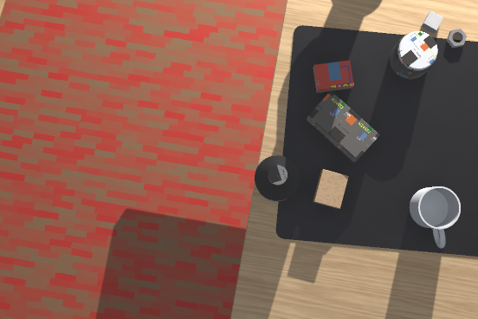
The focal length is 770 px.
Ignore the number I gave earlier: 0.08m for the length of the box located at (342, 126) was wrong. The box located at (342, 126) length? ~0.12m
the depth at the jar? ~1.42m
